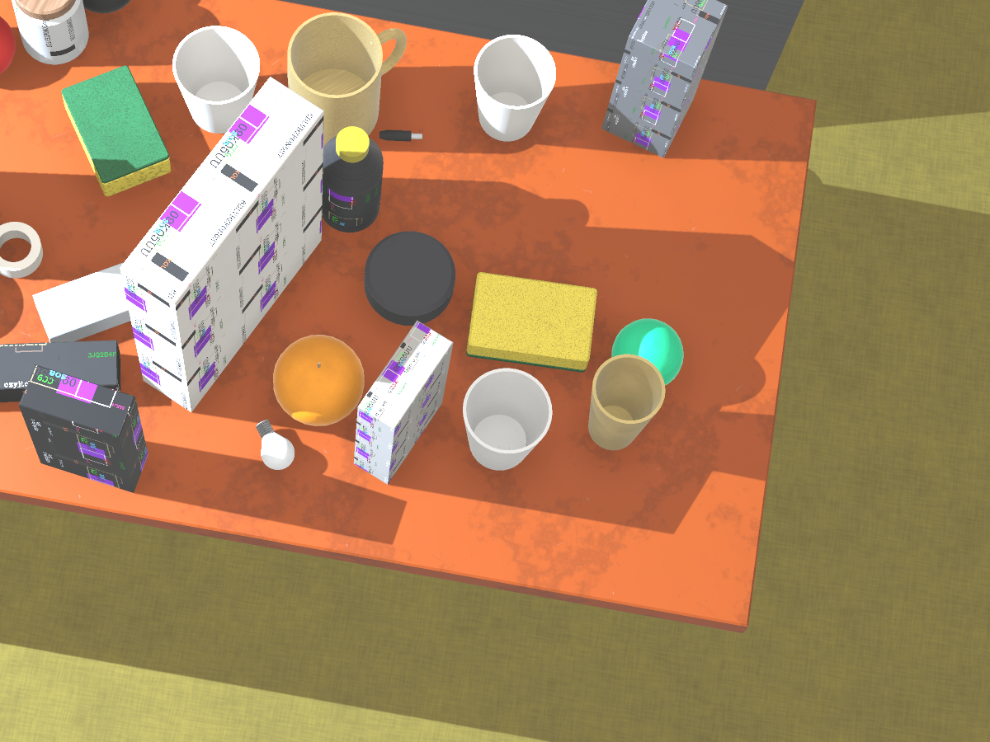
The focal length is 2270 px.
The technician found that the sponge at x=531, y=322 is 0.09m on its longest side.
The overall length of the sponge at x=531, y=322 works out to 0.09m.
